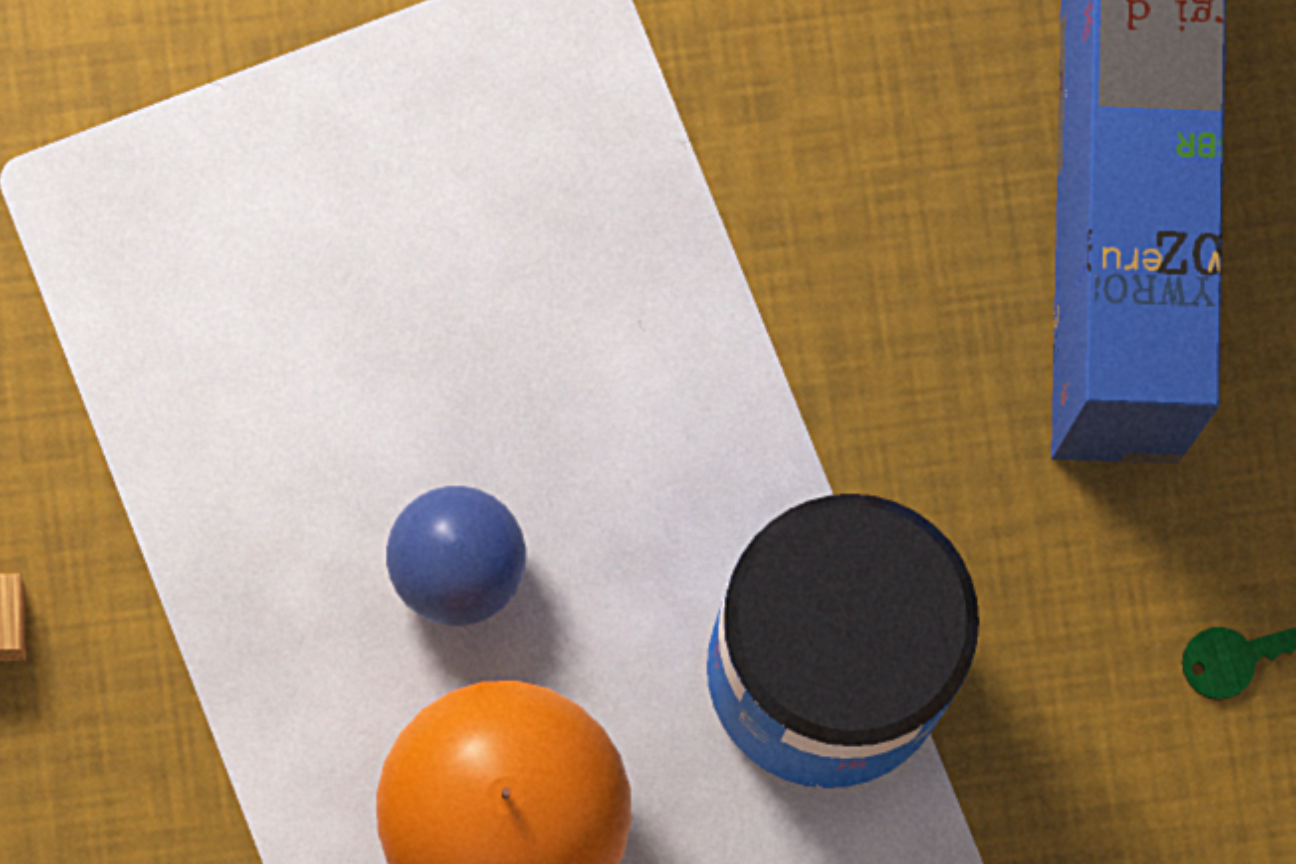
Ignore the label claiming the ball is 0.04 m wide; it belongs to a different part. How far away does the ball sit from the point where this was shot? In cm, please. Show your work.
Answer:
Physical span ≈ 4.1 cm
Edges: (387, 555), (524, 555)
Apparent span = 524 − 387 = 137 px
Focal length ≈ 6220 px
Depth = focal length × physical span / apparent span = 6220 × 4.1 / 137 = 186.1 cm
